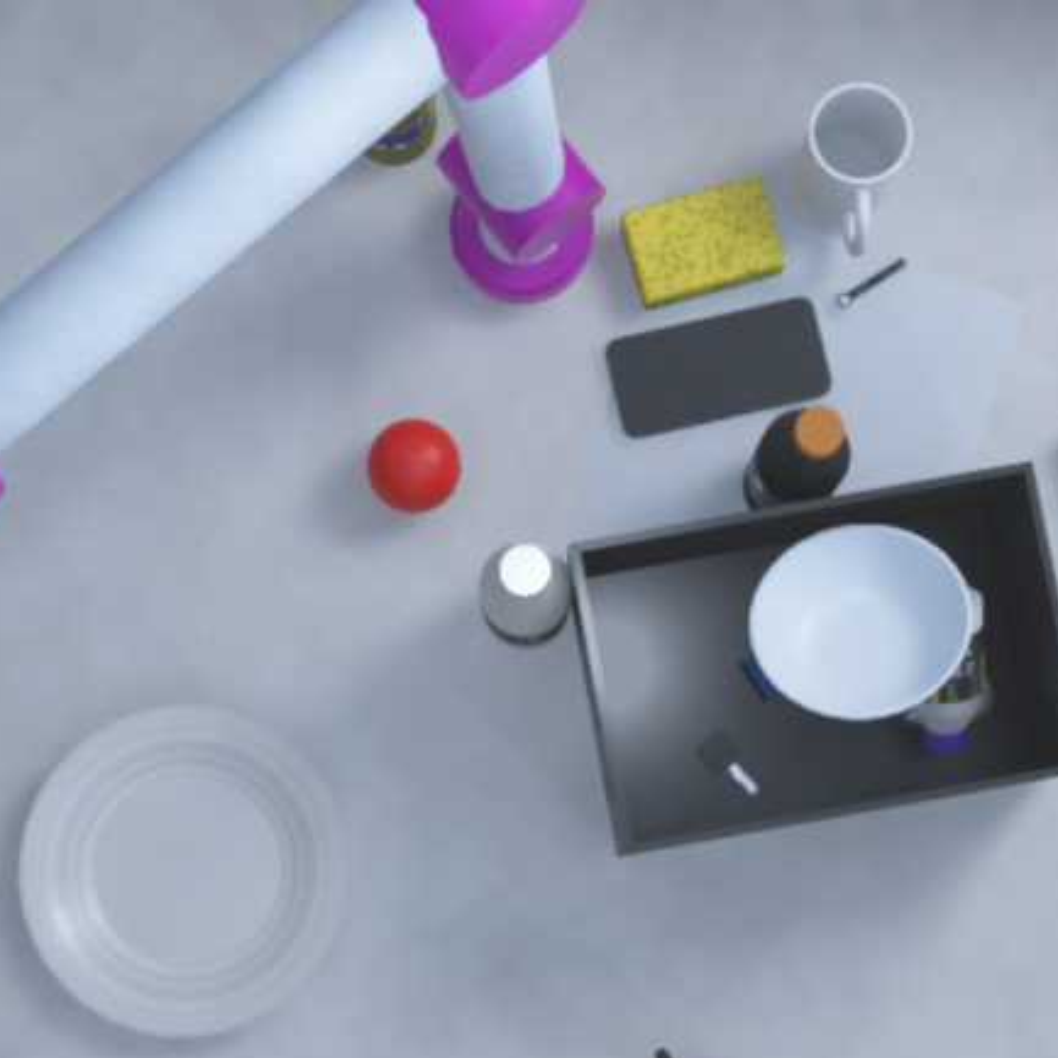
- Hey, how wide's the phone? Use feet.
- 0.2 feet
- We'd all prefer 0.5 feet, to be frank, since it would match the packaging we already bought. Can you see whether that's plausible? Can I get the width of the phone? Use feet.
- 0.2 feet
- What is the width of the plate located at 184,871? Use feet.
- 0.7 feet
